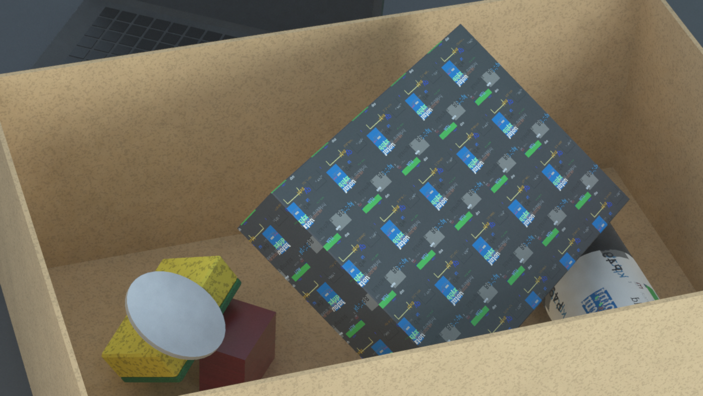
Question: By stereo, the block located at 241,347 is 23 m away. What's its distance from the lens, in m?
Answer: It looks closer to 1.66 m, so I'd double-check that 23 m.

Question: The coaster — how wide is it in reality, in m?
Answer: 0.09 m.

